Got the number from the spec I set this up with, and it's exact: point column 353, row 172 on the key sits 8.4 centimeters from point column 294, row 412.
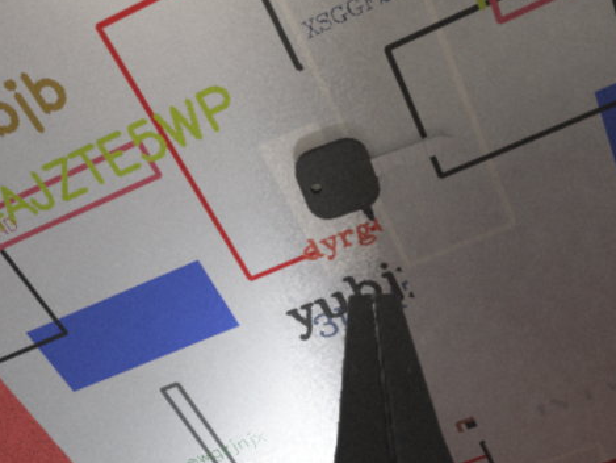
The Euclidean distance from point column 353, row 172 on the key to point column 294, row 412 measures 8.4 centimeters.
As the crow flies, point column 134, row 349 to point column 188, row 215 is 4.8 centimeters.
